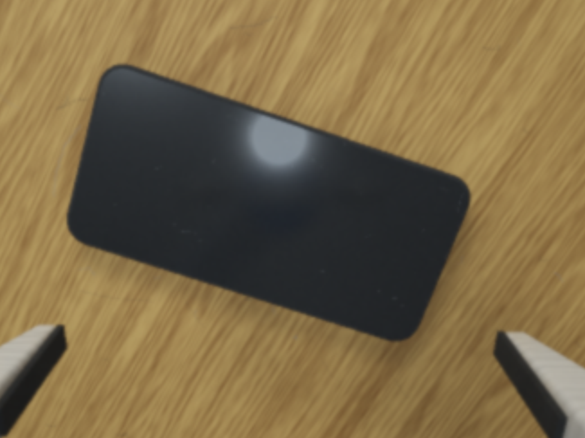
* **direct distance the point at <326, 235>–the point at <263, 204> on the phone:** 29 millimeters.
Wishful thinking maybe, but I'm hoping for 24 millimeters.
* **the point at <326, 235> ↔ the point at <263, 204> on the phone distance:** 29 millimeters.
